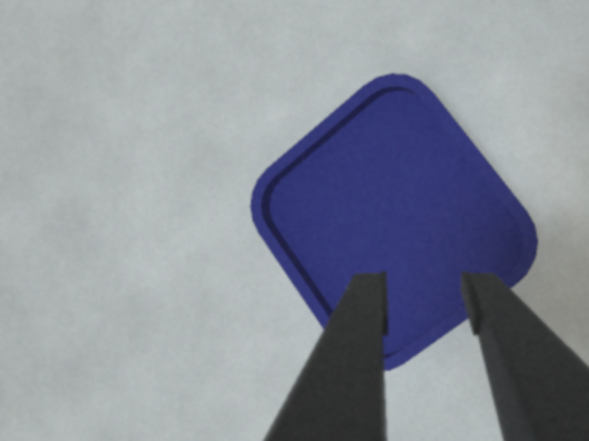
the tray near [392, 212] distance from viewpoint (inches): 12
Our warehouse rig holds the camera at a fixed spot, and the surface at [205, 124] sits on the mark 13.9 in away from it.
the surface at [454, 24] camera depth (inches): 11.6
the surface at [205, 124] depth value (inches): 13.9
